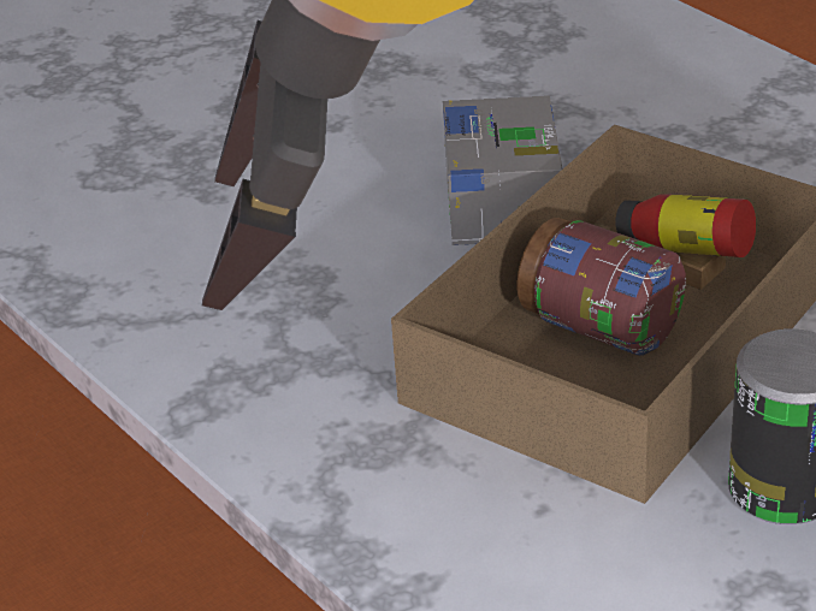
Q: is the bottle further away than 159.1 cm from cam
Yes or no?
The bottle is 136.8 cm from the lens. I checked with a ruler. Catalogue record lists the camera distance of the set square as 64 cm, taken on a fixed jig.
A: No
